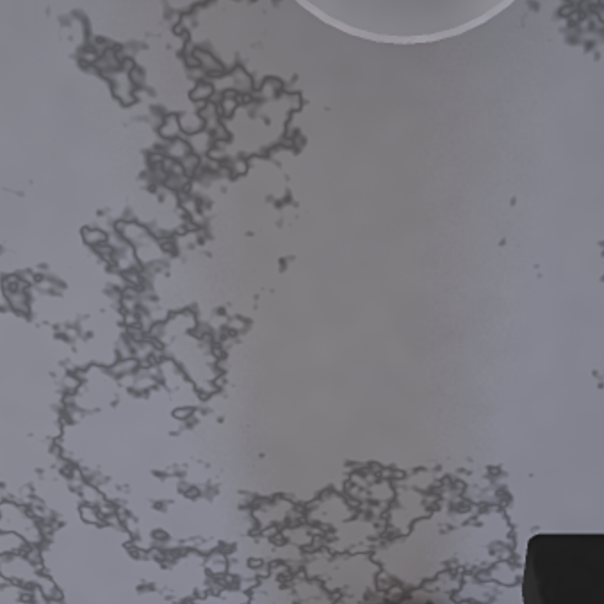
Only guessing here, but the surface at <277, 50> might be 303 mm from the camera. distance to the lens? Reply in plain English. The distance between the lens and the surface at <277, 50> is 405 mm.
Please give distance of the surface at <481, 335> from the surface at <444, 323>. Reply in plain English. The straight-line distance between the surface at <481, 335> and the surface at <444, 323> is 22 mm.
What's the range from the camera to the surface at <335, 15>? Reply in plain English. The range from the camera to the surface at <335, 15> is 358 mm.
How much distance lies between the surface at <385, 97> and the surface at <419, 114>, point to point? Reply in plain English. Going straight from the surface at <385, 97> to the surface at <419, 114> covers 18 mm.
